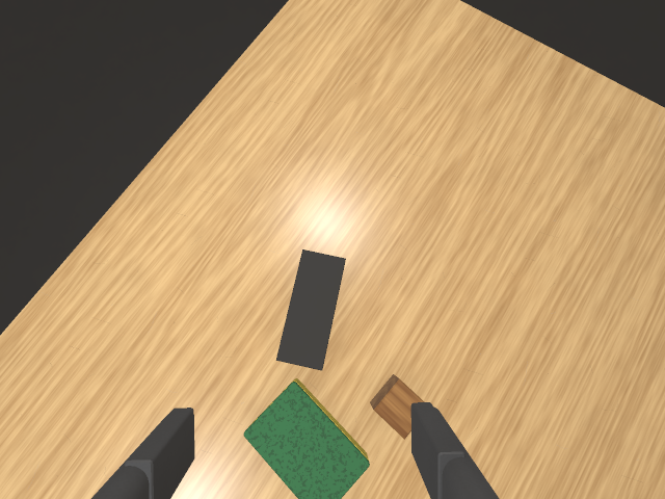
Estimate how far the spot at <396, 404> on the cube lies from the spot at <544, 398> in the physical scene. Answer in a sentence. They're about 7.2 in apart.
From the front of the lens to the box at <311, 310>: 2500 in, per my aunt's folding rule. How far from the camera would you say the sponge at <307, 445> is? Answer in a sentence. It's about 14.2 in away.
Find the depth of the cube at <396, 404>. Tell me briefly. Roughly 14.2 in from the viewpoint.
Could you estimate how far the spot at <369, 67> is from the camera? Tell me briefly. 19.6 in, roughly.
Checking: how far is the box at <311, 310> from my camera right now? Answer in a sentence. About 15.1 in, going by the photo. Is 2500 in a typo?
